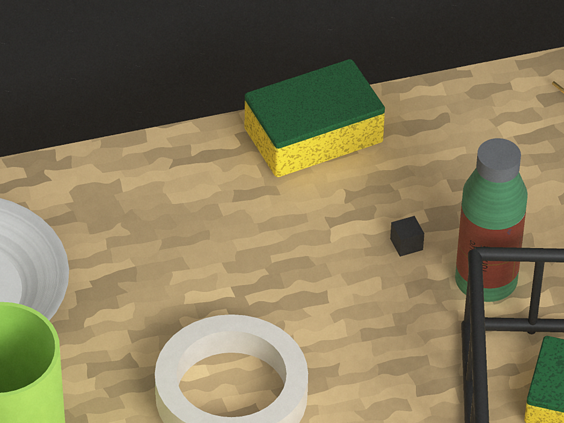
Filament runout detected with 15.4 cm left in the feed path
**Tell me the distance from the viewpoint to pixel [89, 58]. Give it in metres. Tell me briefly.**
Looks like 2.25m.

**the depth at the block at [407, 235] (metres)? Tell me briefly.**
Roughly 2.03m.

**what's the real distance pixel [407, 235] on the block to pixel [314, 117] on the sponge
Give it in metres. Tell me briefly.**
About 0.12m, straight-line.

